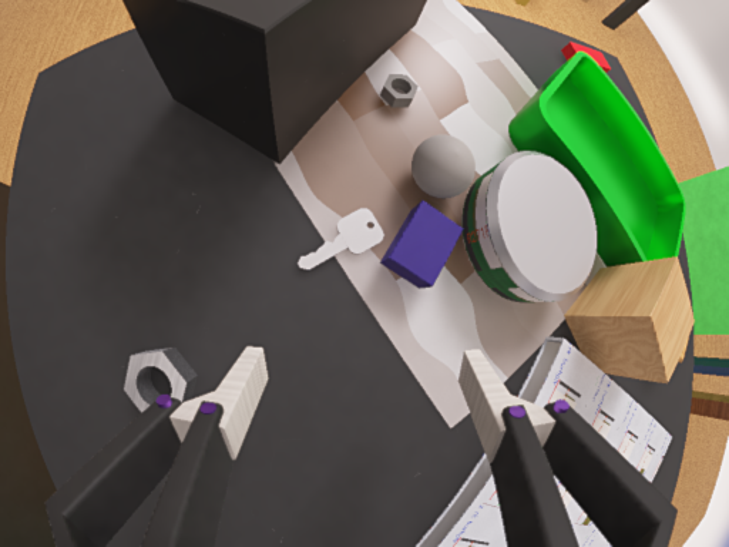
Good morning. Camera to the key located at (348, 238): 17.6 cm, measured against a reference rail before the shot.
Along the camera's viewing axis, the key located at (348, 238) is 17.6 cm out.
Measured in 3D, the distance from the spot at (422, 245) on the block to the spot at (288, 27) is 12.1 cm.
